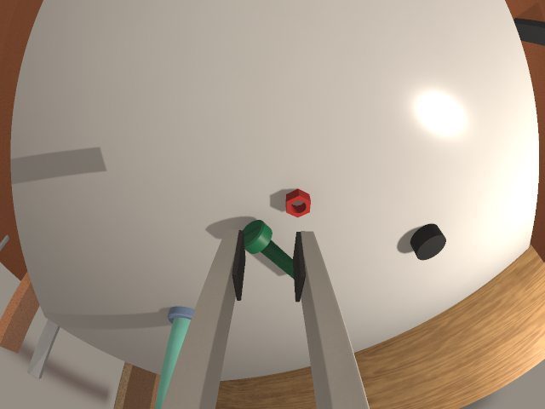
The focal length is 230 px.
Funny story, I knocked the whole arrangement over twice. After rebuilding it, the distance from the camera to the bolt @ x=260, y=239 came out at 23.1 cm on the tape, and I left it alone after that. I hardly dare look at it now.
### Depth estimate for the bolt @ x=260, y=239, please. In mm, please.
231

